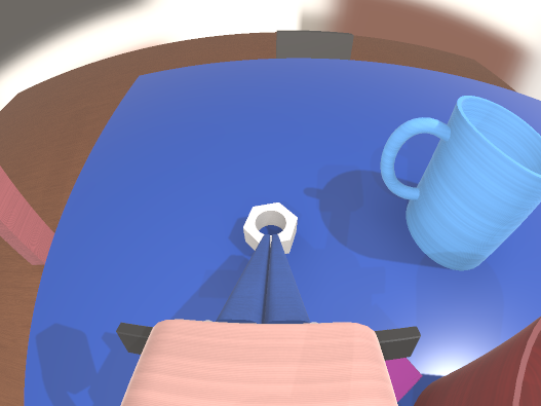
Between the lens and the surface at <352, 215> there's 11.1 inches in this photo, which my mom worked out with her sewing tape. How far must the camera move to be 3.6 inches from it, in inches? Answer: 7.5 inches
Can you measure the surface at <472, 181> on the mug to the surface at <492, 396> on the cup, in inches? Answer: 6.2 inches
